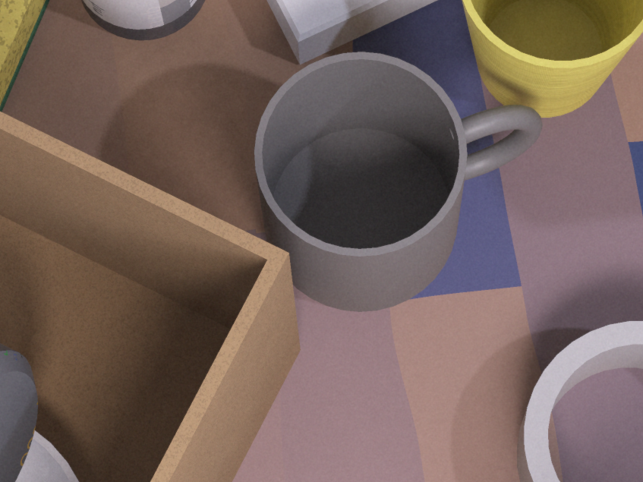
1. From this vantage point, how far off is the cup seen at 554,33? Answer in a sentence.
The camera sees the cup seen at 554,33 at a depth of 1.078 metres.
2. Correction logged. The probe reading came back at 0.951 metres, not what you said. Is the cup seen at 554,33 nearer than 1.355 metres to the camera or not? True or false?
True.
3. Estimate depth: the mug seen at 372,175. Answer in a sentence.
The range from the camera to the mug seen at 372,175 is 0.938 metres.
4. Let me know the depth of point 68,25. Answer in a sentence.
Point 68,25 is at a depth of 0.959 metres.
